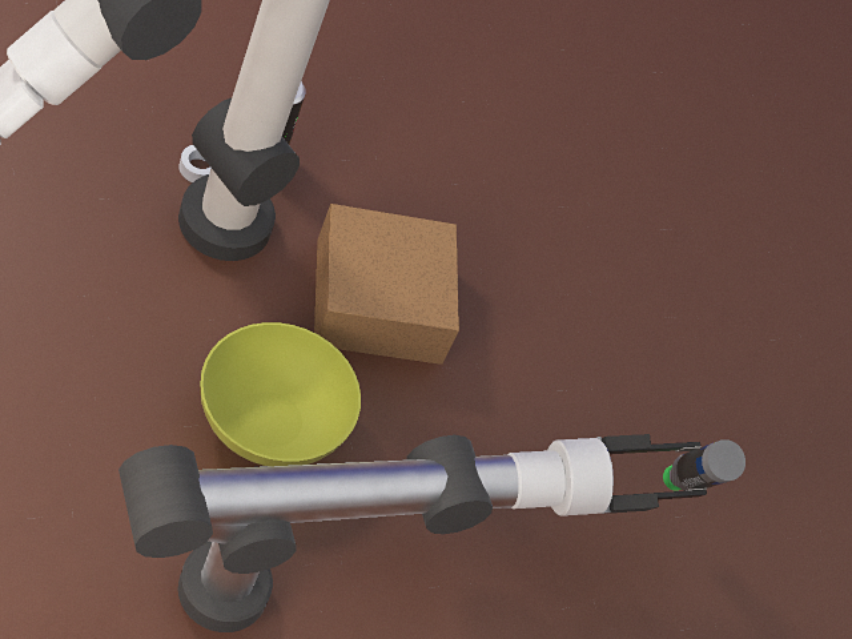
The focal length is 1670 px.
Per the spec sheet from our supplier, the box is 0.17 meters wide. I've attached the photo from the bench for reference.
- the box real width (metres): 0.17
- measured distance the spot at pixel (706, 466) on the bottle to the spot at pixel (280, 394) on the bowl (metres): 0.5
